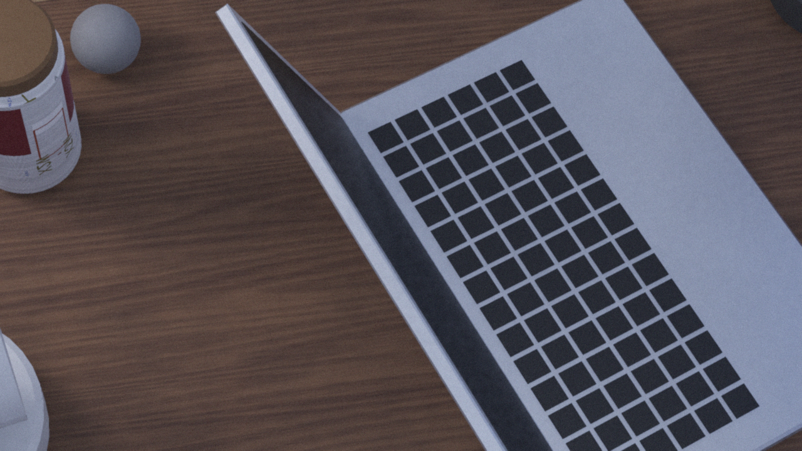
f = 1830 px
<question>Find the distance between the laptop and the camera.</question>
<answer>109.4 cm</answer>
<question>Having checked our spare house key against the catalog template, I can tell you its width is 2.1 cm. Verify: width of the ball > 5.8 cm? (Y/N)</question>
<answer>N</answer>
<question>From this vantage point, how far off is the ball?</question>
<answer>110.4 cm</answer>
